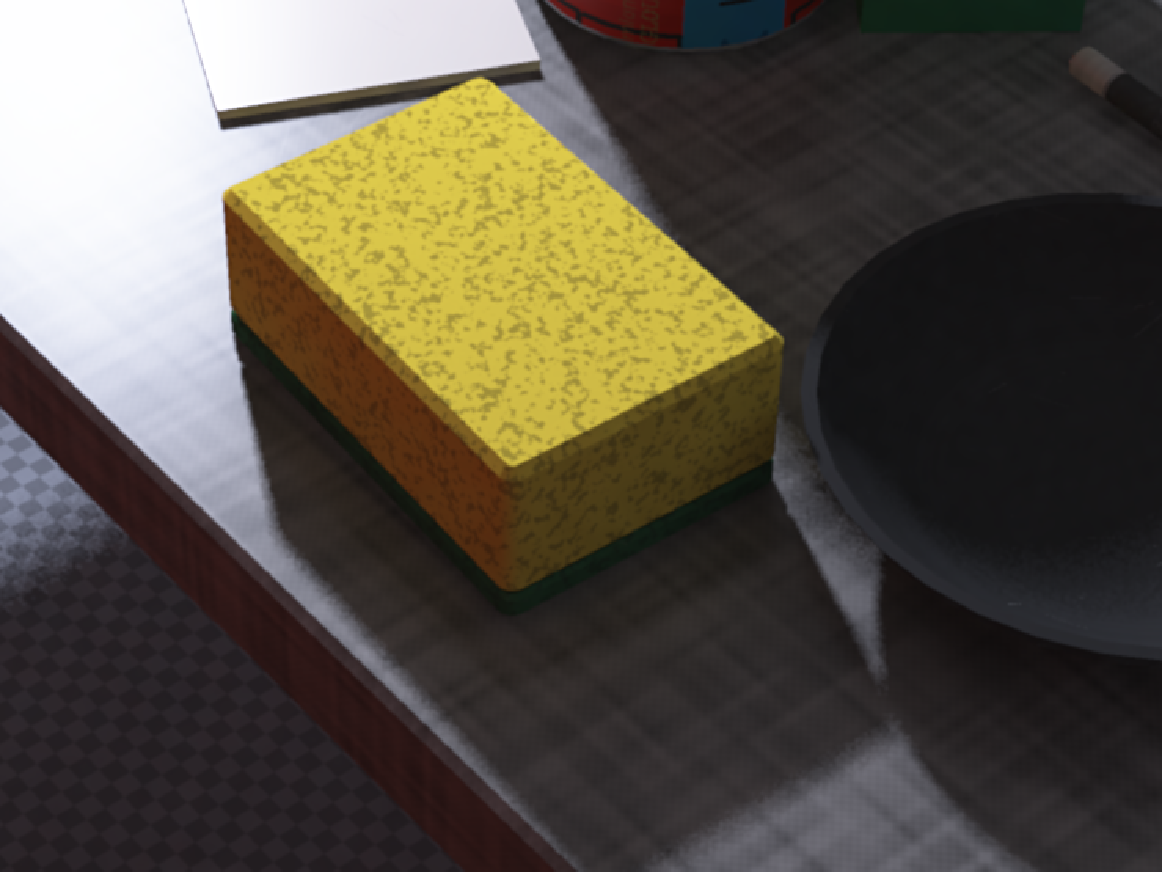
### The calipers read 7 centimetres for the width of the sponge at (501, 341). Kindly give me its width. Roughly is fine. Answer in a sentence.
The width across the sponge at (501, 341) works out to 7 centimetres.

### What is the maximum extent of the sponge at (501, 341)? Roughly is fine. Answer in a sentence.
The overall length of the sponge at (501, 341) works out to 10 centimetres.

